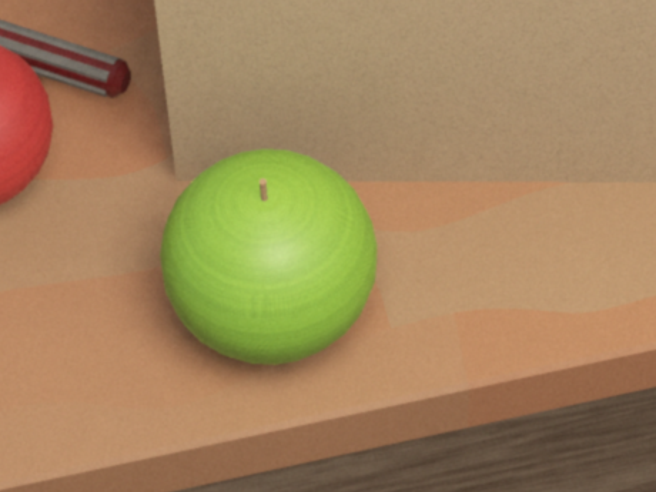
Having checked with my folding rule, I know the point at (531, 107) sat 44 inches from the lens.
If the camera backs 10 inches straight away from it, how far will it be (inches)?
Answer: 54
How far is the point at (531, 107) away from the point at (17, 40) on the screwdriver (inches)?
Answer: 7.9
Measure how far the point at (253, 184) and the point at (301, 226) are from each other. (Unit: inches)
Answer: 0.9
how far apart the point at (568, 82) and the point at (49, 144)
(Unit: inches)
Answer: 7.5
